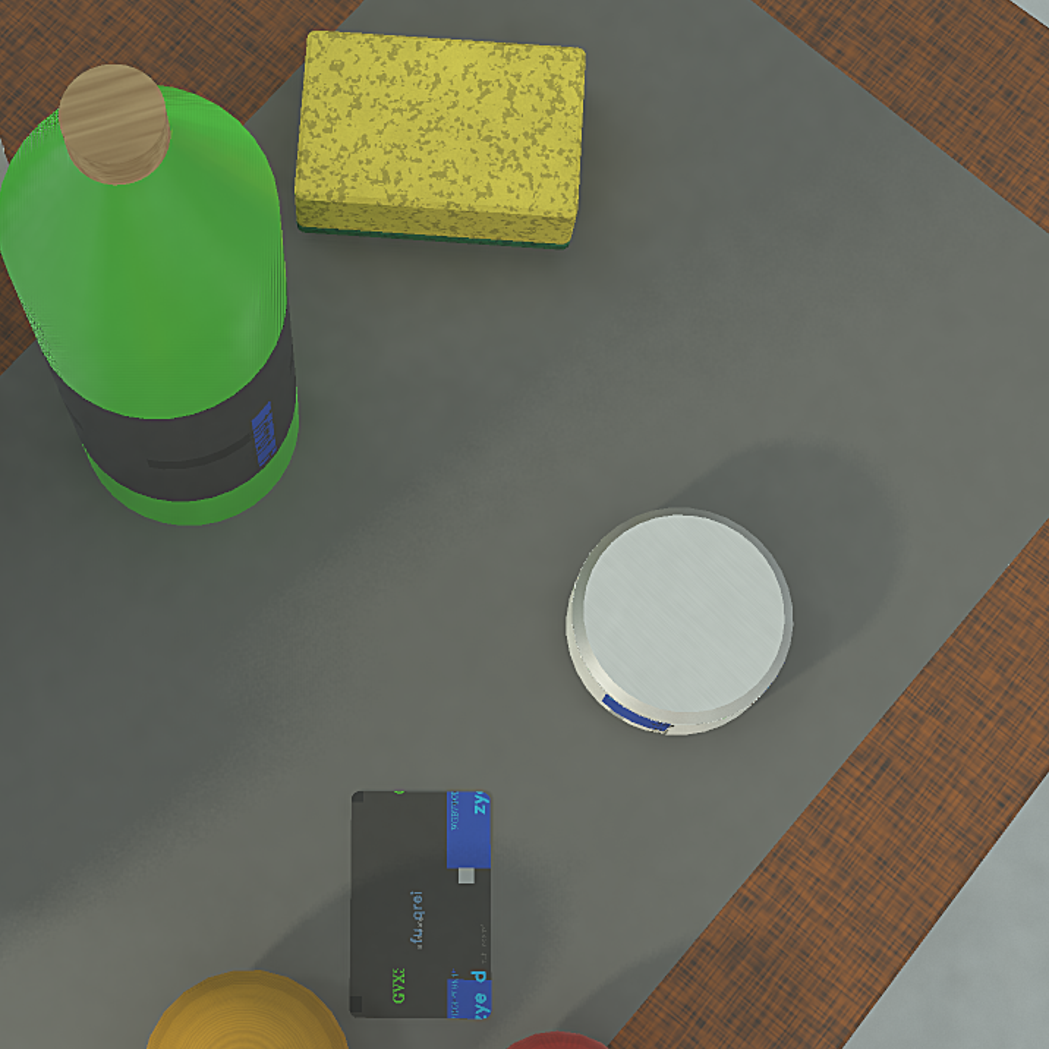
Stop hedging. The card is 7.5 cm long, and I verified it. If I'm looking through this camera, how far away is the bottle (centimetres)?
62 centimeters.
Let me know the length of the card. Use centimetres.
7.5 centimeters.
